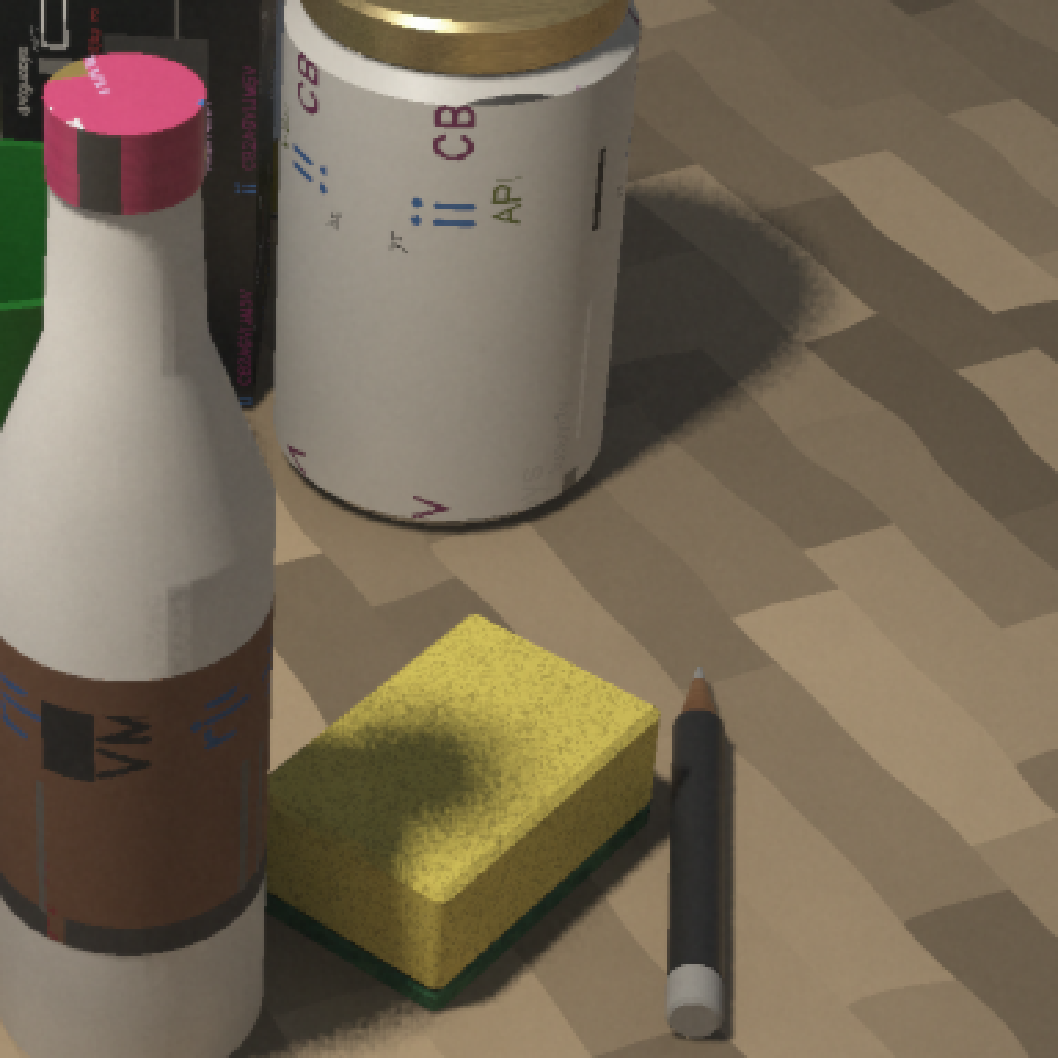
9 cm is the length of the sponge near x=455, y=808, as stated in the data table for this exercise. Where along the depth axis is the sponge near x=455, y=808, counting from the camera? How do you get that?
Real size ≈ 9.0 cm (your figure)
Edges: (307, 935), (593, 677)
Size in the image = √((593 − 307)² + (935 − 677)²) = 385 px
Focal length ≈ 3340 px
Distance = focal length × real size ÷ size in the image = 3340 × 9.0 ÷ 385 = 78.1 cm
